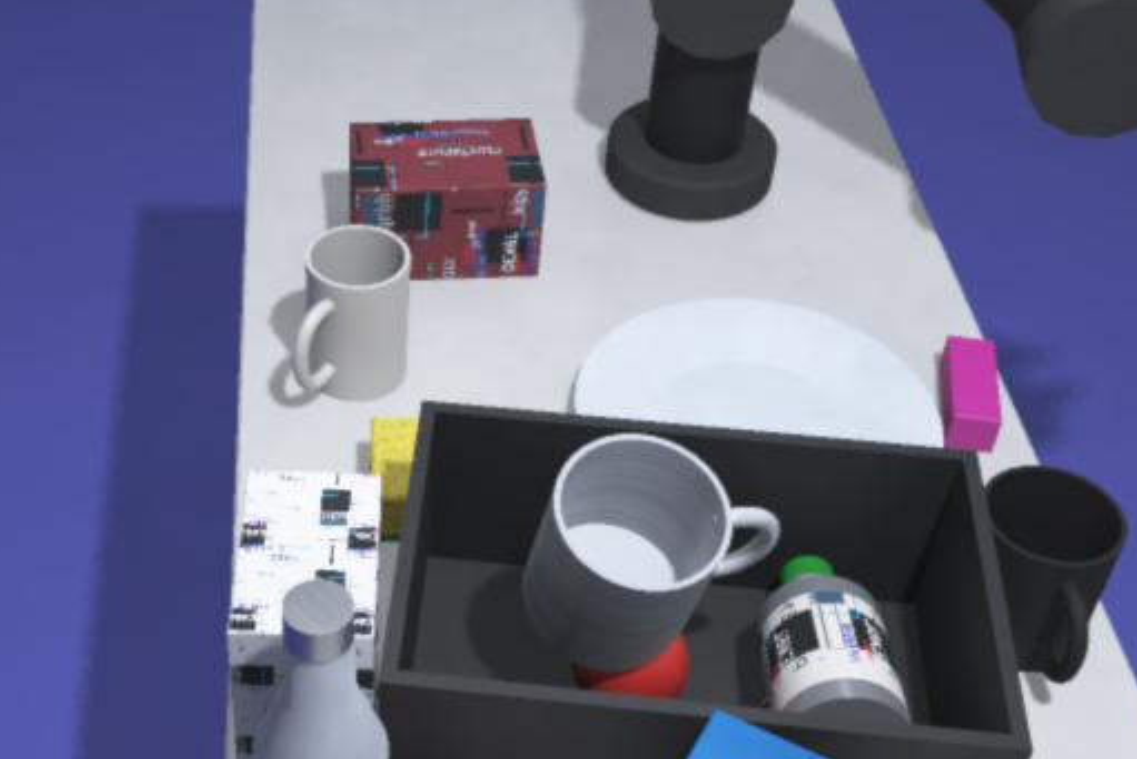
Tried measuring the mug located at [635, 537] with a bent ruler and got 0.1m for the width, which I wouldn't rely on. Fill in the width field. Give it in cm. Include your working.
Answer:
Distance from the camera: about 88.0 cm
Endpoints: (541, 633), (706, 468)
Size in pixels = sqrt((706 - 541)^2 + (633 - 468)^2) = 233 px
Focal length: about 1740 px
Real size = distance from the camera * size in pixels / focal length = 88.0 * 233 / 1740 = 11.8 cm
